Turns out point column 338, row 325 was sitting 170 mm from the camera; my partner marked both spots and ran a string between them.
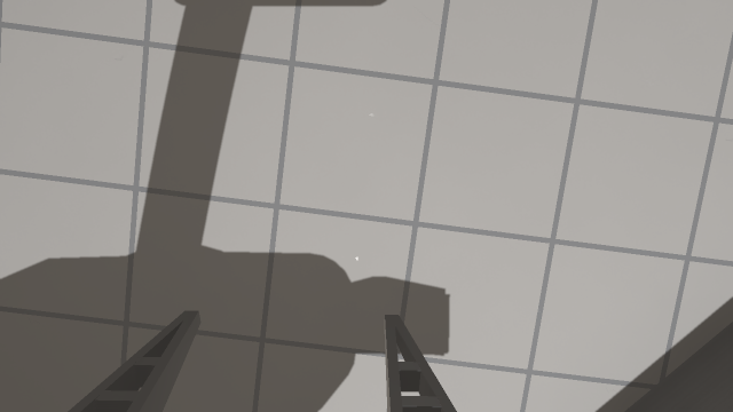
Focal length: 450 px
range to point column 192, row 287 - 168 mm
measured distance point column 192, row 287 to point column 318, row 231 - 52 mm
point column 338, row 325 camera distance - 170 mm
